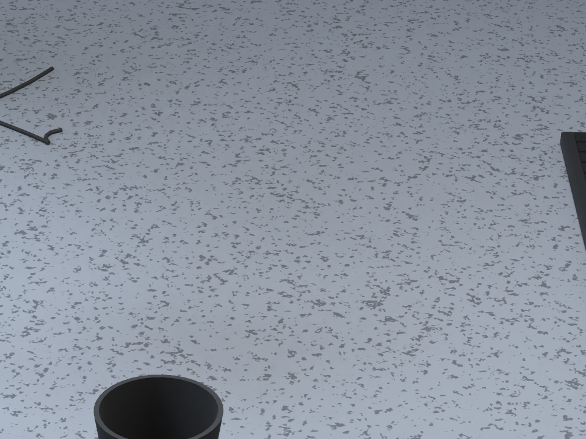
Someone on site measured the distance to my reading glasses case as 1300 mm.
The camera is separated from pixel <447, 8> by 1886 mm.
